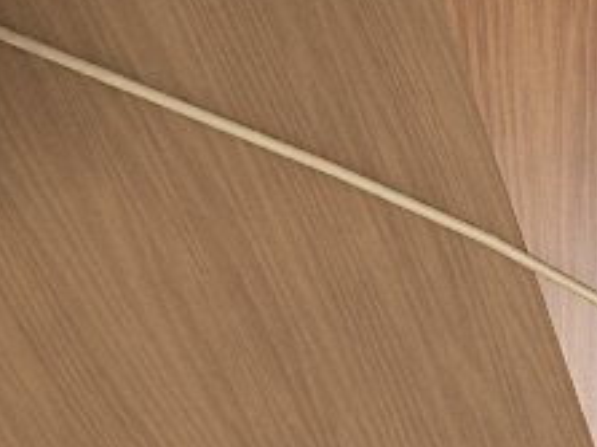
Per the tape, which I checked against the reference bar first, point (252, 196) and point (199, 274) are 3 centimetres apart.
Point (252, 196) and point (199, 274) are 3 centimetres apart.
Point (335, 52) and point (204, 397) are 12 centimetres apart.
